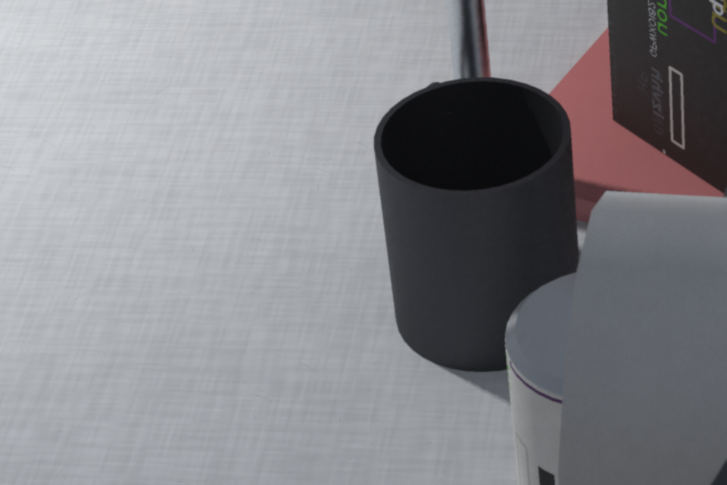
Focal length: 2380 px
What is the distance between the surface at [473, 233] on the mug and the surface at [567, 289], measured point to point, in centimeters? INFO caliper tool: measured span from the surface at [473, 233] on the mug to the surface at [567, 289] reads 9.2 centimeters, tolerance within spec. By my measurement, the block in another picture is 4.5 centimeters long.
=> 9.2 cm
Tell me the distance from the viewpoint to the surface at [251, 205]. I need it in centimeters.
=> 115 cm
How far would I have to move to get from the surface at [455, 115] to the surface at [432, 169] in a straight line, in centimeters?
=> 2.8 cm
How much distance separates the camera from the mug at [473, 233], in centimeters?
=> 99.1 cm
